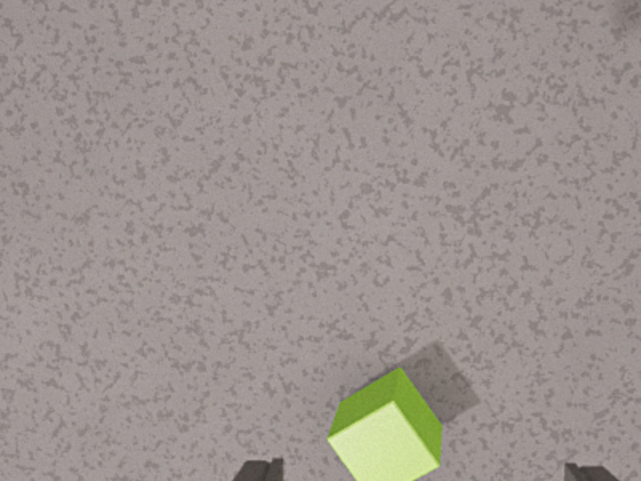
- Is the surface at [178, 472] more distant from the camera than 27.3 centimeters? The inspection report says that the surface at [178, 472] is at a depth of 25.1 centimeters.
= no
